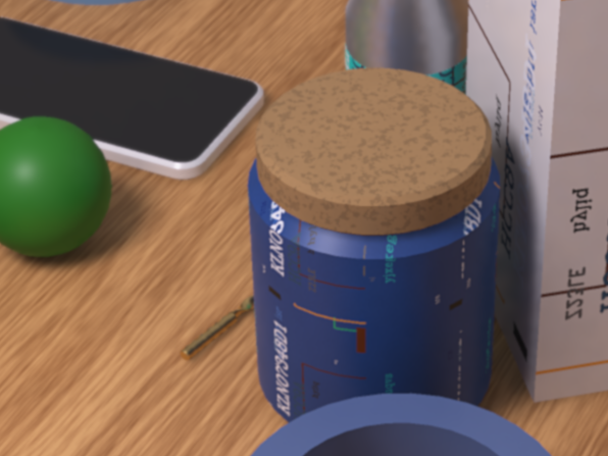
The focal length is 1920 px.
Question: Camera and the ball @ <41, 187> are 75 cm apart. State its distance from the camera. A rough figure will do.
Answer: 75 cm

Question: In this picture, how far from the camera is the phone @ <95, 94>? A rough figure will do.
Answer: approximately 87 cm

